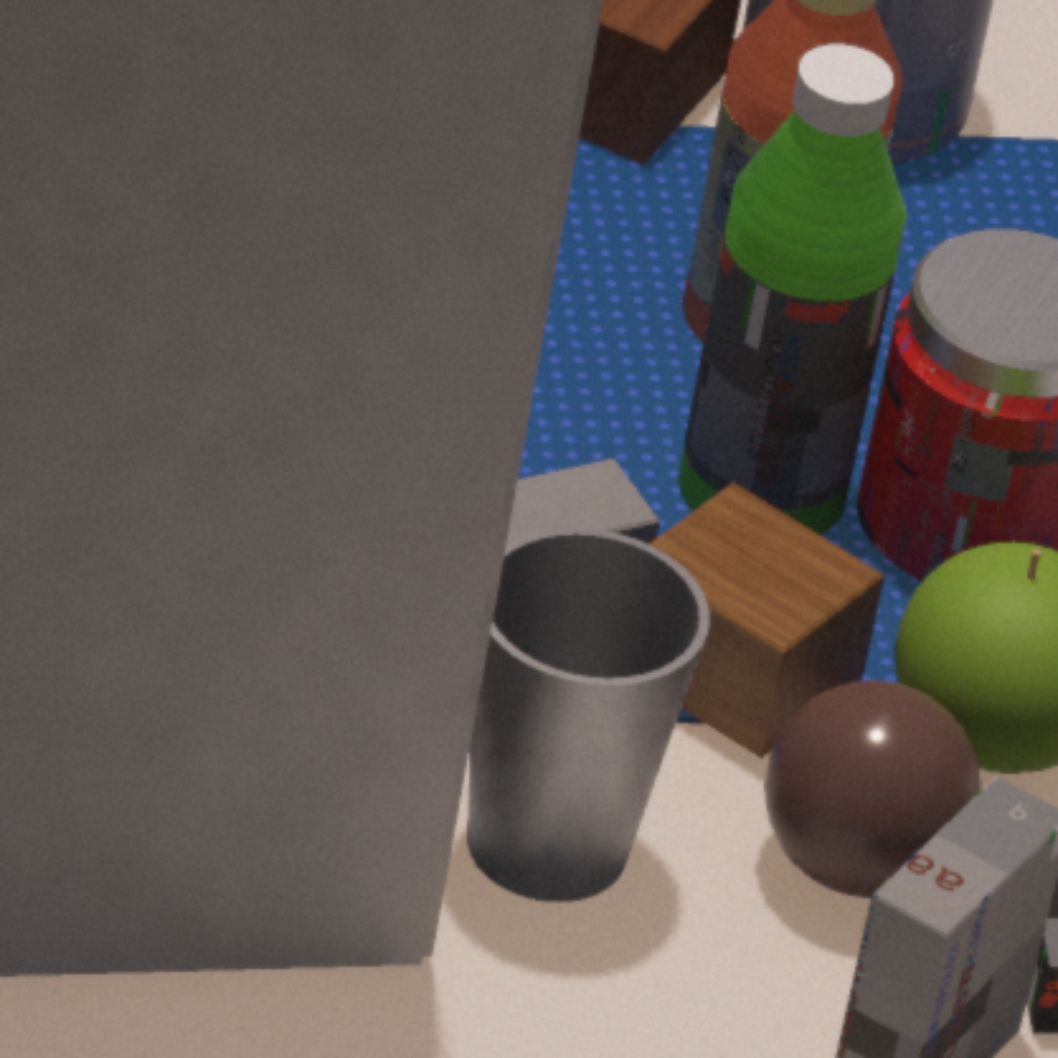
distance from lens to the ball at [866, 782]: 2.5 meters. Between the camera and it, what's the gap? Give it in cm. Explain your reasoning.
Depth ≈ 250.0 cm, as given
There's nothing to calculate: the depth is 250.0 cm.
